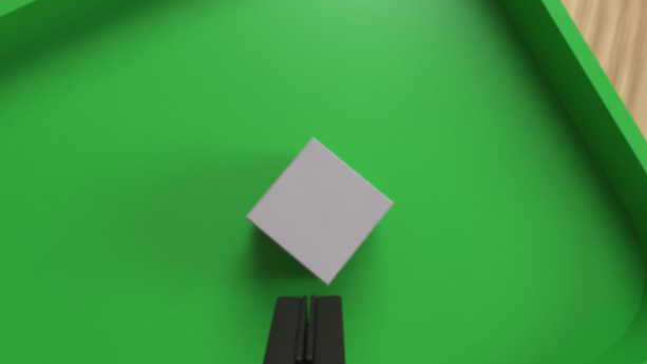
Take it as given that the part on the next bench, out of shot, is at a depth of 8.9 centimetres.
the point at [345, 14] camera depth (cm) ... 25
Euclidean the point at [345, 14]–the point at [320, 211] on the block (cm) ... 11
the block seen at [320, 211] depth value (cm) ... 20
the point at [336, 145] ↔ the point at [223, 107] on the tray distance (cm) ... 6
